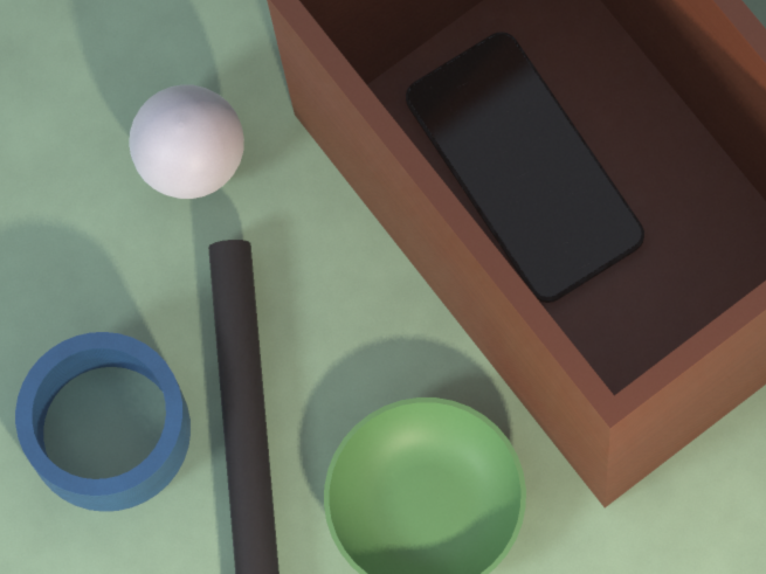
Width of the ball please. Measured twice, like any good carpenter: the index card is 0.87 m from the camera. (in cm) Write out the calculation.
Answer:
Distance ≈ 205.9 cm
Edge pixels: (136, 117), (237, 167)
Span in the image = sqrt((237 - 136)^2 + (167 - 117)^2) = 113 px
Focal length ≈ 3560 px
Real span = distance * span in the image / focal length = 205.9 * 113 / 3560 = 6.5 cm
